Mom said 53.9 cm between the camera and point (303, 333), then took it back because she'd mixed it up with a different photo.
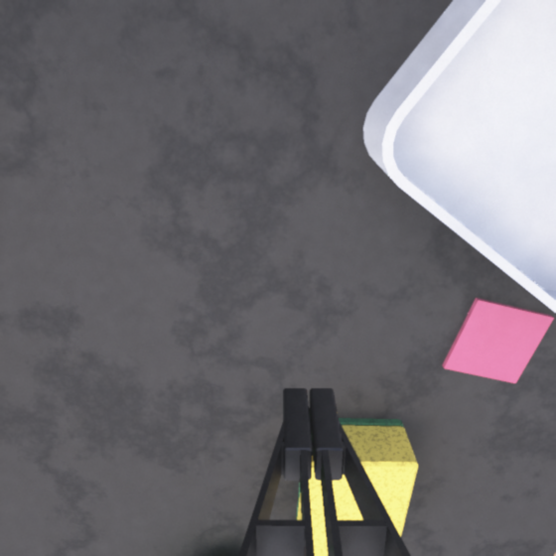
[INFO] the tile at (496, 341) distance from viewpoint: 30.1 cm.
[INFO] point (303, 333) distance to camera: 29.8 cm.
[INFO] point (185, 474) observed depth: 34.5 cm.
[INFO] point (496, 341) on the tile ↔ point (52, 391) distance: 28 cm.
